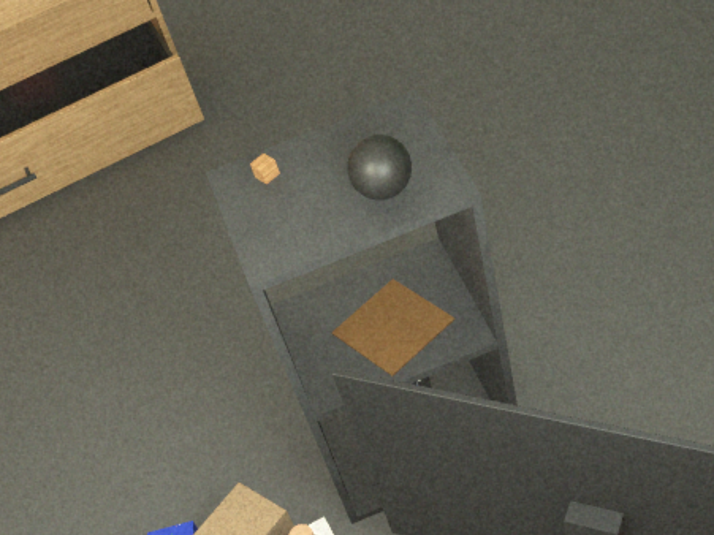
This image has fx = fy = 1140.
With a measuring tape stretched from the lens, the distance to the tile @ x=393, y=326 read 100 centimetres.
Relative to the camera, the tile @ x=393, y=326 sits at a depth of 100 centimetres.
